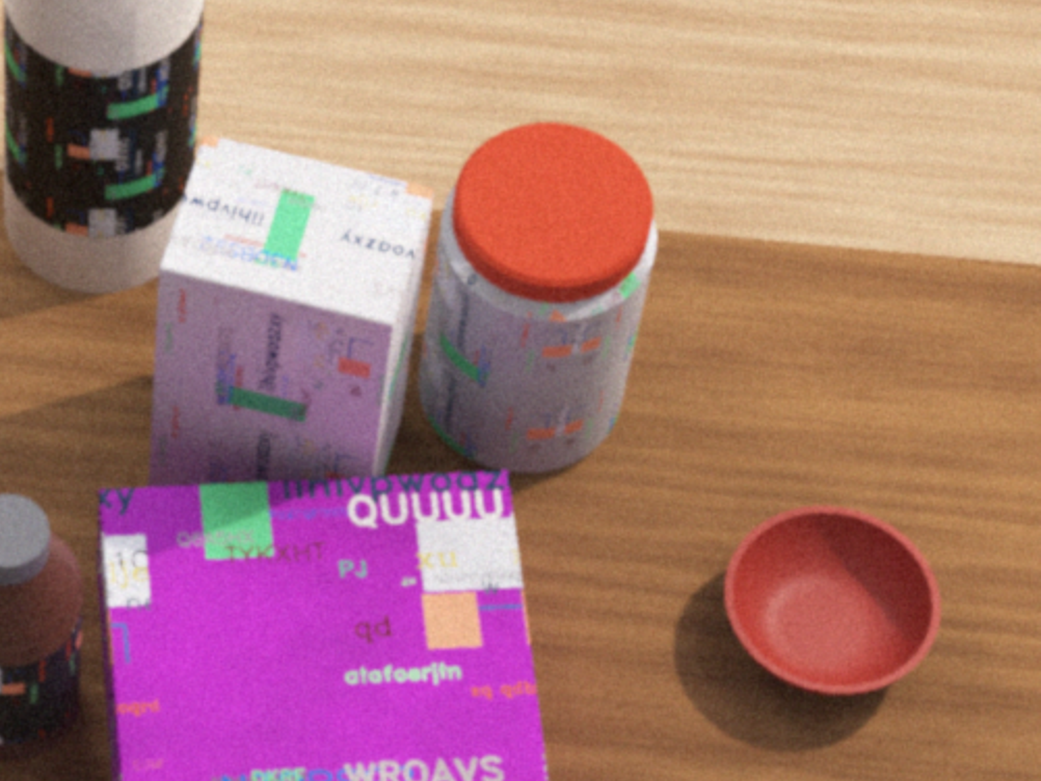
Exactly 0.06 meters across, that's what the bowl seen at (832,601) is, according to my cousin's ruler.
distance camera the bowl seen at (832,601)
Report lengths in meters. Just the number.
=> 1.28
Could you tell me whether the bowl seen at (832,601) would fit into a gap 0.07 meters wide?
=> yep
